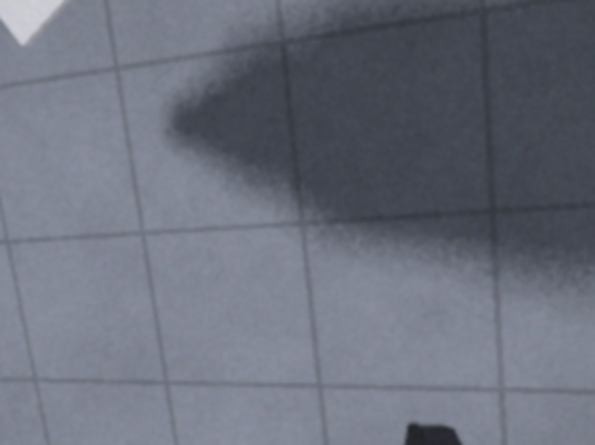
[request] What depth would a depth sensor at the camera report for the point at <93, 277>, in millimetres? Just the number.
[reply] 229
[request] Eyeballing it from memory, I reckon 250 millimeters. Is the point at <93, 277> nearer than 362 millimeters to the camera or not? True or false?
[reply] true
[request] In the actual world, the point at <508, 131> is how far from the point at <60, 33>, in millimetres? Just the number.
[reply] 138
